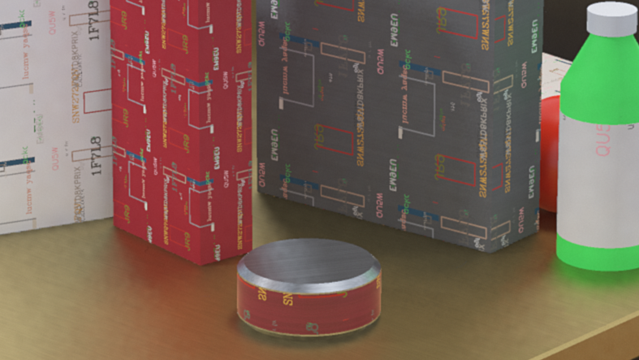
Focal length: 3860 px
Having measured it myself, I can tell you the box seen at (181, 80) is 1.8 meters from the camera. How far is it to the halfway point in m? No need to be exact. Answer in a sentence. That comes to 0.9 meters.
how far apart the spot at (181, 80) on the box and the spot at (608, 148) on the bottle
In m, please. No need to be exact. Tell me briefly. Straight line: 0.2 meters.
